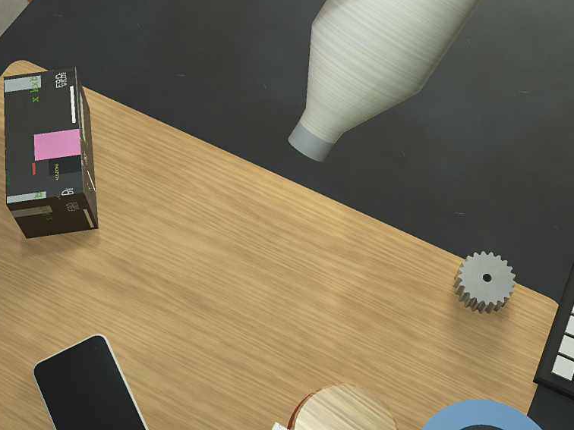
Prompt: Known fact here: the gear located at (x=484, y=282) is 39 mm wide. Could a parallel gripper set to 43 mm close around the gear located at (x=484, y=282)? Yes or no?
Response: Yes.

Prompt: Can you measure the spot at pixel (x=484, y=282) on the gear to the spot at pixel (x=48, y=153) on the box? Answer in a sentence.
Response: I get 324 mm.

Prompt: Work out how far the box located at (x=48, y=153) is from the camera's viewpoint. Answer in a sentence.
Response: The camera is 636 mm from the box located at (x=48, y=153).

